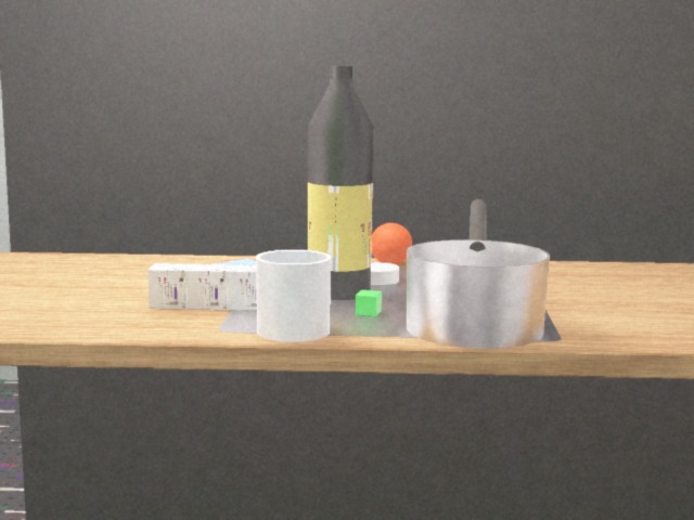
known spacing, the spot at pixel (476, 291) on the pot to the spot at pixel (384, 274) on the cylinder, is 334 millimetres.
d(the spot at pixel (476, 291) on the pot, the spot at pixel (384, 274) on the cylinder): 334 millimetres.
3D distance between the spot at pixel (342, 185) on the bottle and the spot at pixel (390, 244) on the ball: 250 millimetres.
